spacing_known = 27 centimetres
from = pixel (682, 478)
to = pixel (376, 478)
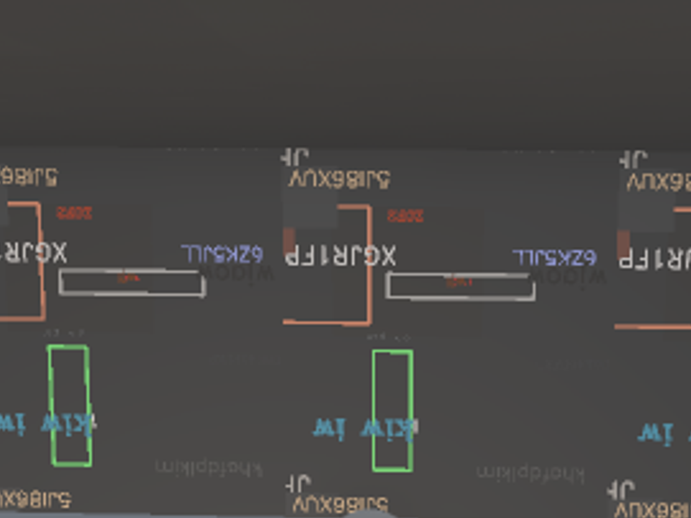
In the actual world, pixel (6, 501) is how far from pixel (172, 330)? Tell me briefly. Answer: Straight line: 22.1 centimetres.
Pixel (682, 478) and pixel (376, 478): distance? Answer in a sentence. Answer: I get 27 centimetres.
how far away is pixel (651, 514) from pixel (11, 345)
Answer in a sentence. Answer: It comes to 58.6 centimetres.
